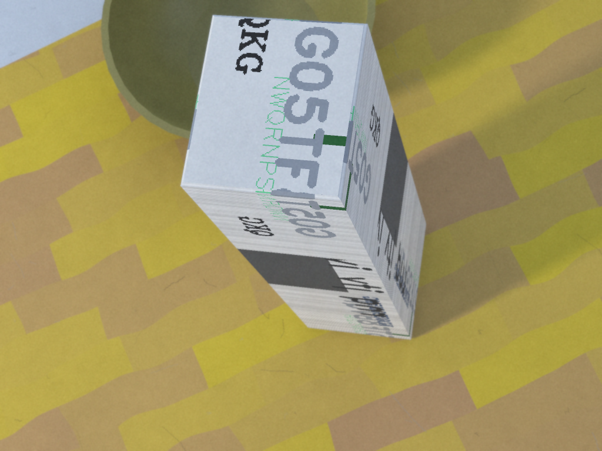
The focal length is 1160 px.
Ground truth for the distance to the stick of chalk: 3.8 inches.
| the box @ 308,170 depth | 10.8 inches |
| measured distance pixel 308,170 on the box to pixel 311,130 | 0.4 inches |
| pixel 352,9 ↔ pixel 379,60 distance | 1 inch |
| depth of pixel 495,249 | 17.2 inches |
